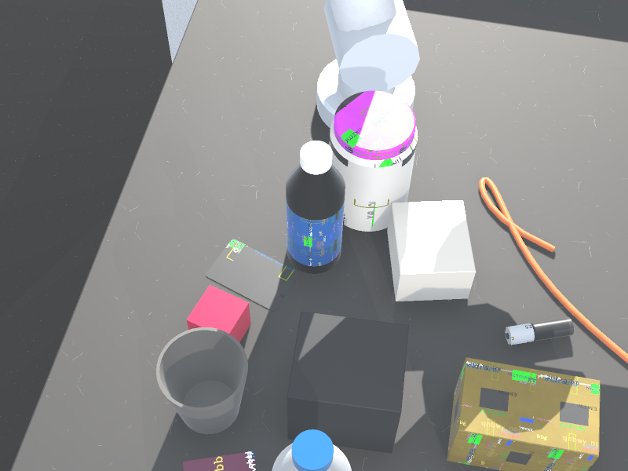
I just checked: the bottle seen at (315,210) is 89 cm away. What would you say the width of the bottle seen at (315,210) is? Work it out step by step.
Distance from the camera: about 89.0 cm (as stated)
Opposite edges: (286, 207), (343, 207)
Apparent span = 343 - 286 = 57 px
Focal length: about 910 px
Real span = distance from the camera * apparent span / focal length = 89.0 * 57 / 910 = 5.6 cm
